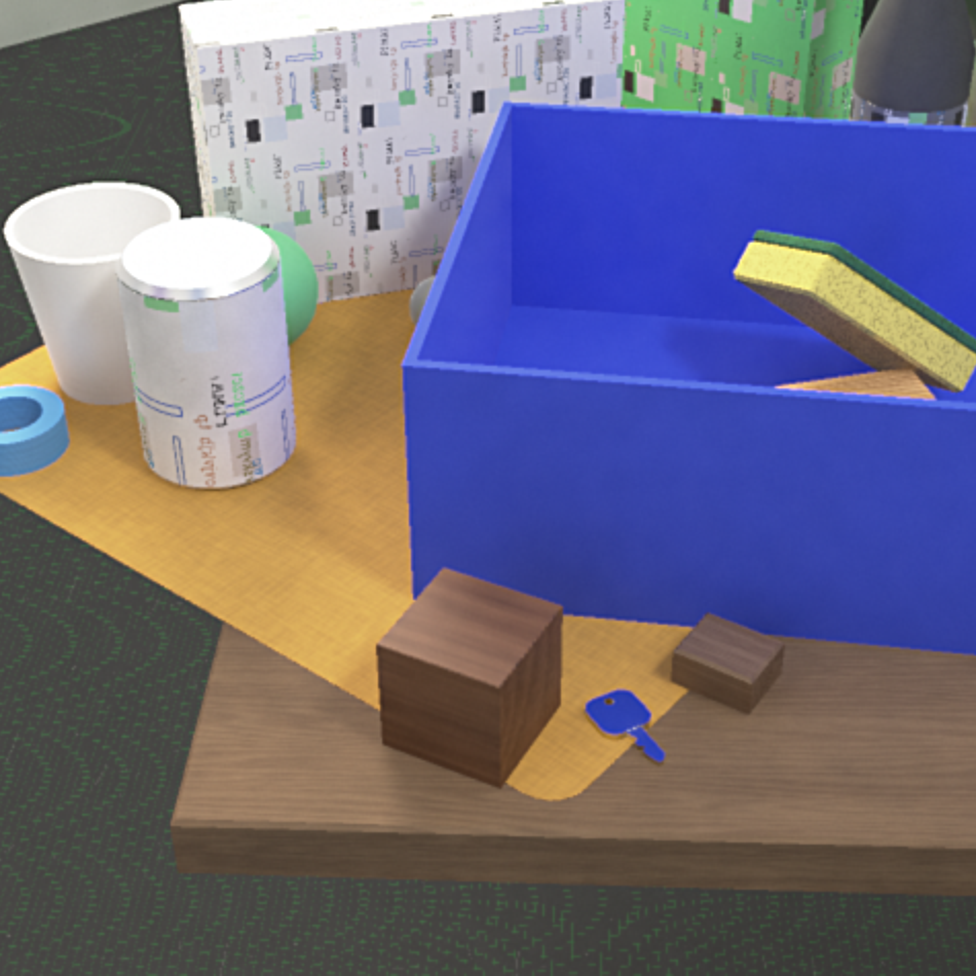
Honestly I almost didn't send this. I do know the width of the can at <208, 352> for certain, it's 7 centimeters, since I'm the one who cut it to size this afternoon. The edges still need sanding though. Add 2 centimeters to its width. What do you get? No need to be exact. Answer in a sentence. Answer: It works out to 9 centimeters.
